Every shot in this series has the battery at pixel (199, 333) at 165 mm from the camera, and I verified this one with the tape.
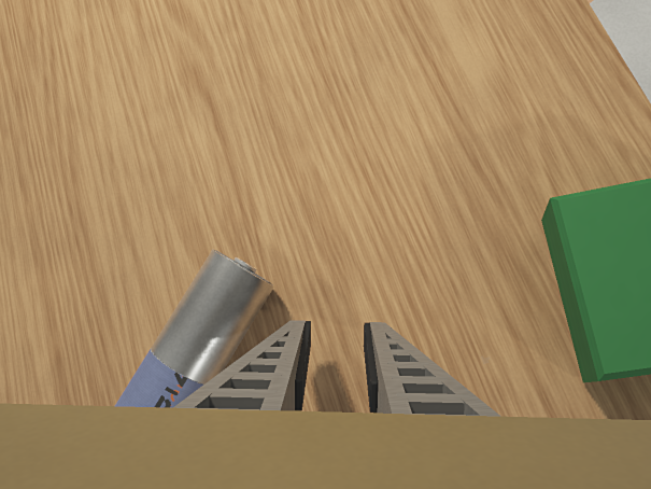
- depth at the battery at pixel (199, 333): 165 mm
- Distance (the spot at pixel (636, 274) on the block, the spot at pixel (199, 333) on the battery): 114 mm
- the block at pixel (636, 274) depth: 139 mm
